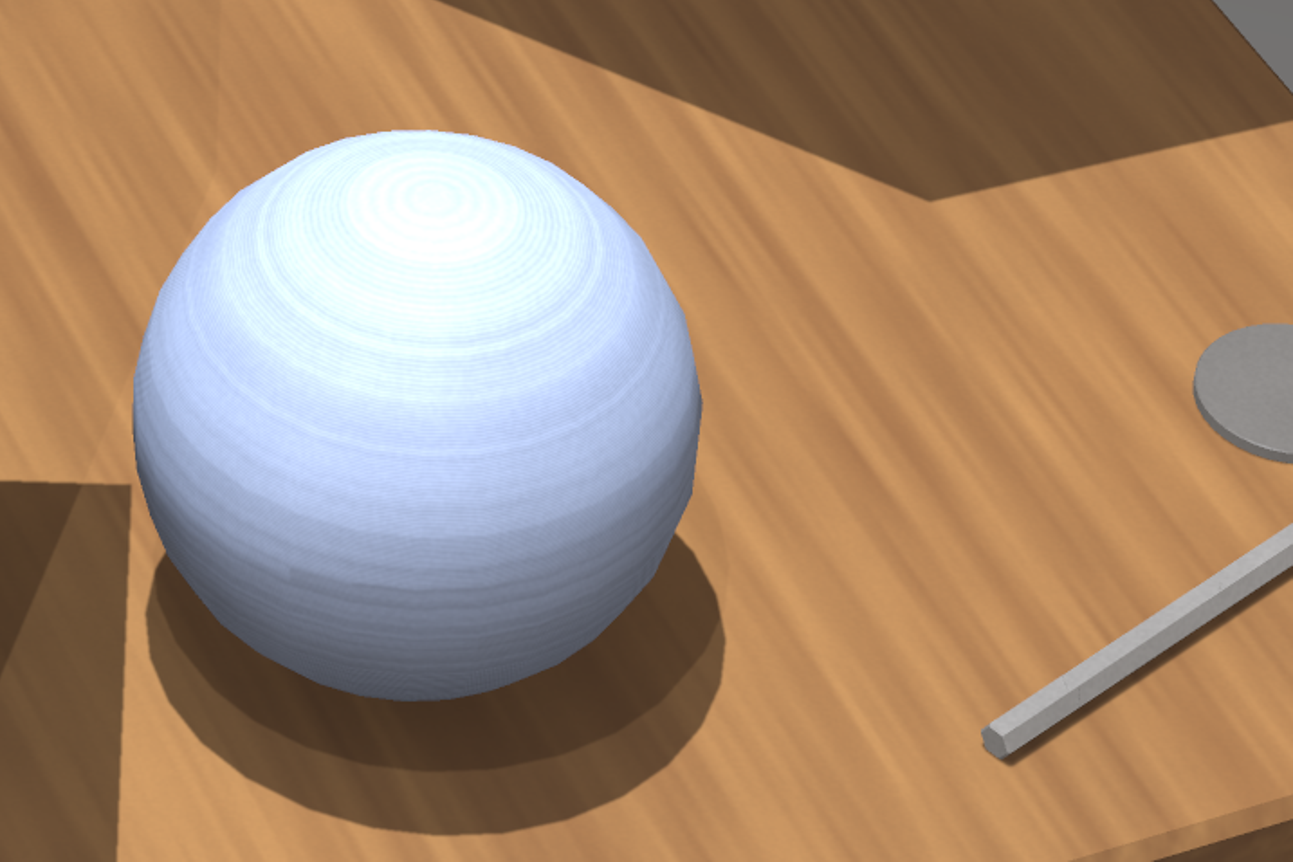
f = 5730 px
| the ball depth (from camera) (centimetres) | 63.9 |
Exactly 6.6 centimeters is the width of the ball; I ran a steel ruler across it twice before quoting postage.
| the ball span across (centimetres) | 6.6 |
